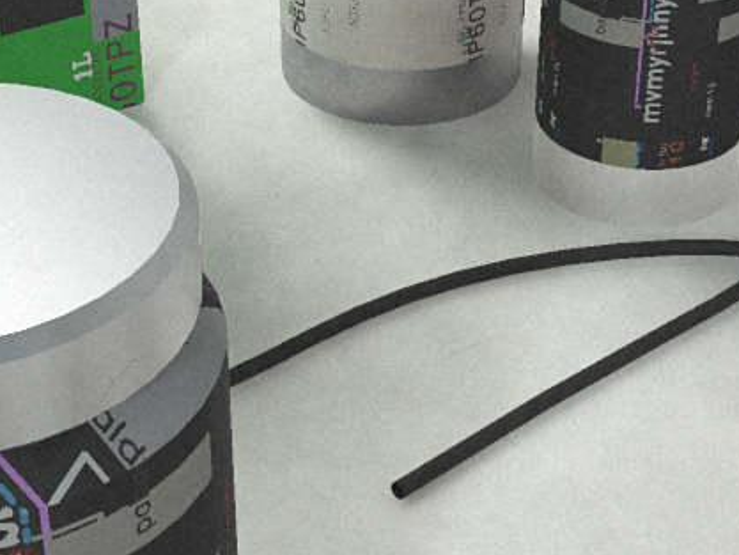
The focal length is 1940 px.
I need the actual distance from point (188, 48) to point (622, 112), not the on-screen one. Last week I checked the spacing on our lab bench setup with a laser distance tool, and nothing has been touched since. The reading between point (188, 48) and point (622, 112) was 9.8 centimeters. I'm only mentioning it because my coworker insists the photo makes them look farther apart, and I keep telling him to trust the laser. 9.8 centimeters
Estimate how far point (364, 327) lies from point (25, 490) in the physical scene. Around 14.4 centimeters
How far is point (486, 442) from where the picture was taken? Around 27 centimeters
